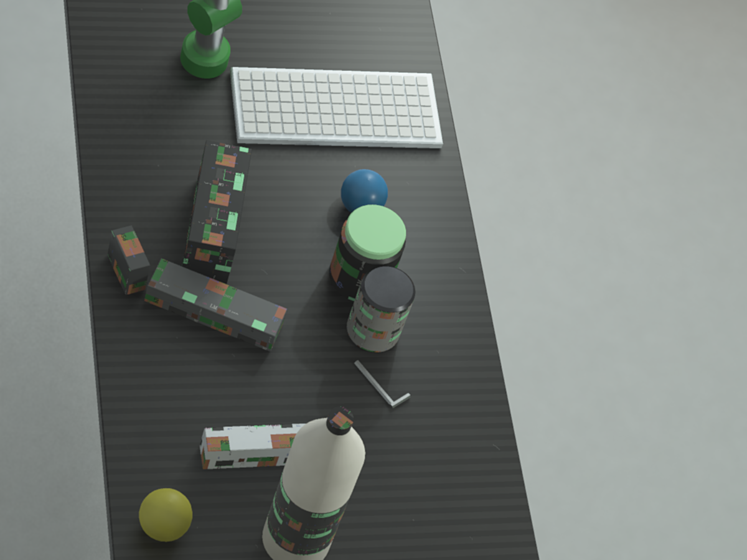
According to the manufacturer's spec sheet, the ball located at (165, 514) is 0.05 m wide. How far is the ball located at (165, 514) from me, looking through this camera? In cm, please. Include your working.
Physical size ~ 5.0 cm (your figure)
Endpoints: (139, 514), (192, 514)
Apparent size = 192 - 139 = 53 px
Focal length ~ 2250 px
Distance from the camera = focal length * physical size / apparent size = 2250 * 5.0 / 53 = 212.3 cm
